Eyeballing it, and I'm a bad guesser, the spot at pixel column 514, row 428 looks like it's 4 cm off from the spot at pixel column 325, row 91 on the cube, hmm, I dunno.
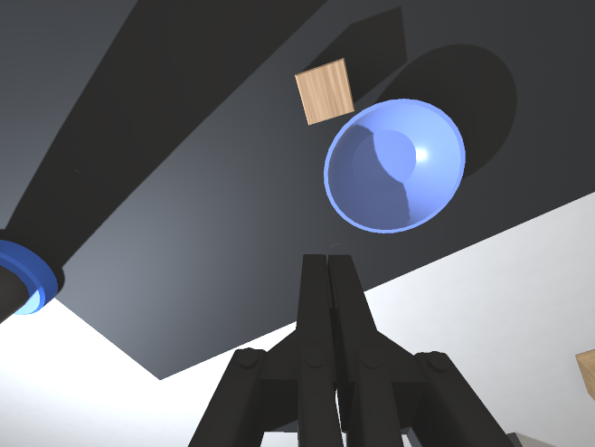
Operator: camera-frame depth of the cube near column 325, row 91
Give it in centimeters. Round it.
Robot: 18
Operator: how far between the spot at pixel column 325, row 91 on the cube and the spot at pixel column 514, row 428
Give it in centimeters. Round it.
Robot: 205
